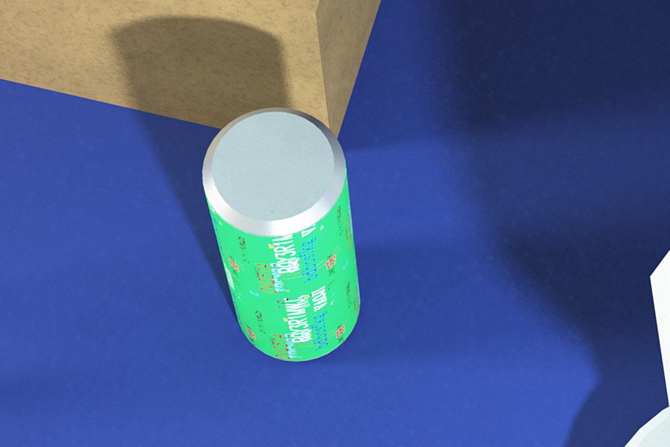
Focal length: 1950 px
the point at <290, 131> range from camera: 28.3 inches
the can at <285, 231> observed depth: 27.8 inches
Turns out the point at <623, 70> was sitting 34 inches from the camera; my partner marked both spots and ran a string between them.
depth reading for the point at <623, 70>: 34 inches
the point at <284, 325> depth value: 30.4 inches
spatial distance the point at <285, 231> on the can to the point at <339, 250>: 1.8 inches
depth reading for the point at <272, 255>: 28 inches
